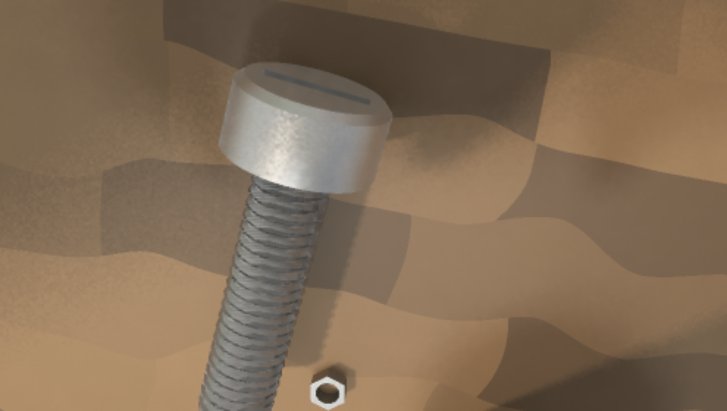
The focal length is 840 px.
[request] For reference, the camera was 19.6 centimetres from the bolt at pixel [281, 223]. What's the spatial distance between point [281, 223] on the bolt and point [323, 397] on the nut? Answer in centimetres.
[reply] Straight line: 6.7 centimetres.
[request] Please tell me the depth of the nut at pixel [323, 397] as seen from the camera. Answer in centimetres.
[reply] It's 24.1 centimetres away.
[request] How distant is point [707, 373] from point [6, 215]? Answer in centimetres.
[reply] It comes to 19.5 centimetres.
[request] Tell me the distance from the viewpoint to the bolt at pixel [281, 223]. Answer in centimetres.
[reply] The camera is 19.6 centimetres from the bolt at pixel [281, 223].
